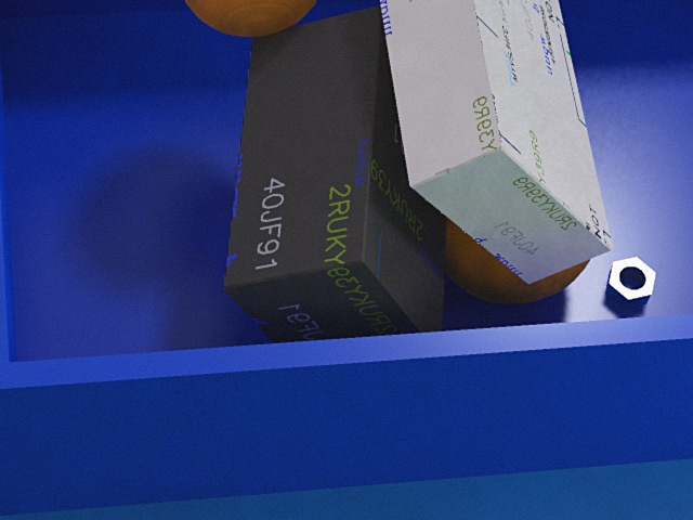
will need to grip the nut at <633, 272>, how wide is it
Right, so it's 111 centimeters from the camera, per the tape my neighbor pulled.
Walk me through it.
Depth = 111.0 cm (from the question)
Edge pixels: (607, 279), (652, 288)
Size in pixels = √((652 − 607)² + (288 − 279)²) = 46 px
Focal length ≈ 1980 px
Real size = depth × size in pixels ÷ focal length = 111.0 × 46 ÷ 1980 = 2.6 cm
